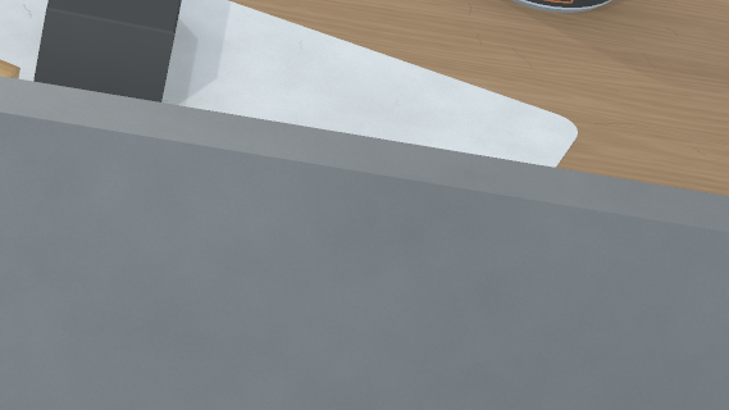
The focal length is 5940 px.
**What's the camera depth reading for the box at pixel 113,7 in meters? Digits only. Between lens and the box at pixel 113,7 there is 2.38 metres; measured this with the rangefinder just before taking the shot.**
2.38

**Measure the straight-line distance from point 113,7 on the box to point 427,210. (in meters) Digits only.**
0.63

